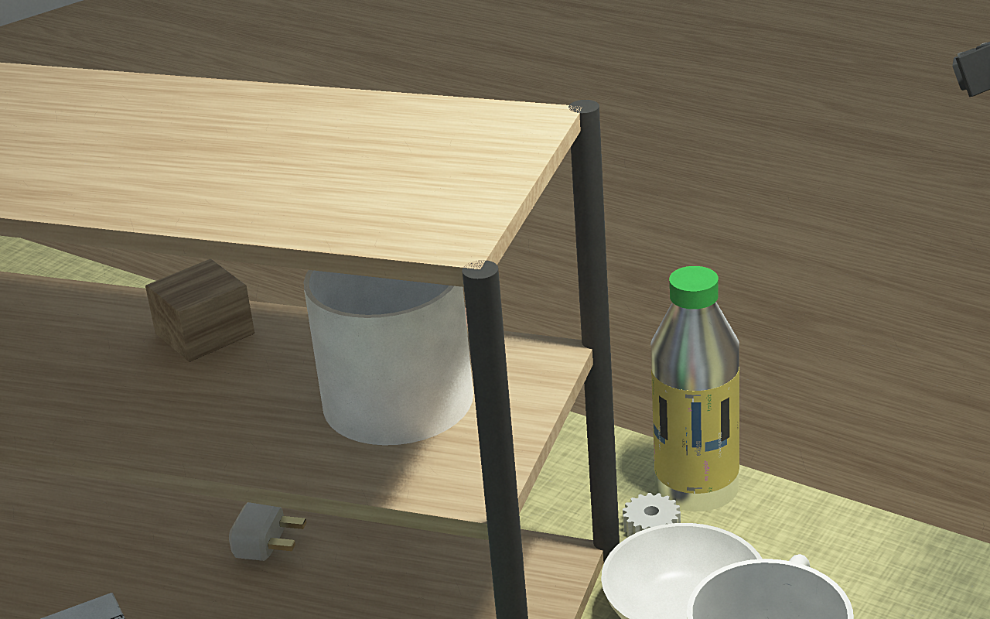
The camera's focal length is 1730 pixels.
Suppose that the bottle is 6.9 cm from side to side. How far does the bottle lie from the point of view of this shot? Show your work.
True size = 6.9 cm, as given
Edges: (652, 388), (739, 388)
Apparent size = 739 - 652 = 87 px
Distance = focal length * true size / apparent size = 1730 * 6.9 / 87 = 137.2 cm
